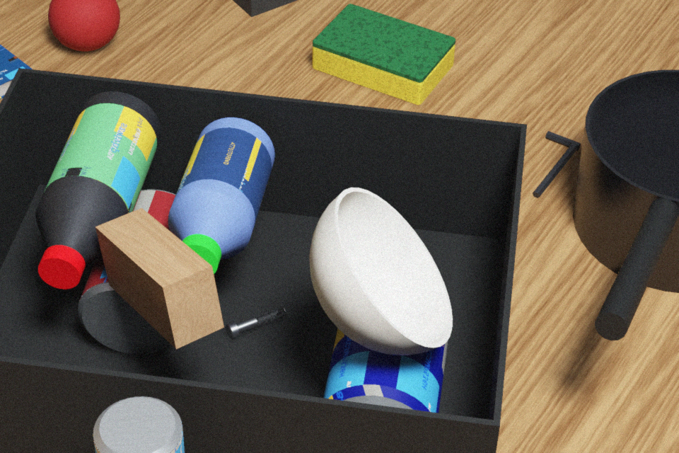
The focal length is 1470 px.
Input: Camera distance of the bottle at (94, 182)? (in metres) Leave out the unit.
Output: 1.046
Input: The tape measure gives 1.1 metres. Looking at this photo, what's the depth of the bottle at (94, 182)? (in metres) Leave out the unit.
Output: 1.1
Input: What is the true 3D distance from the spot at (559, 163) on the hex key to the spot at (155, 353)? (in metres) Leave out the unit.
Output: 0.417
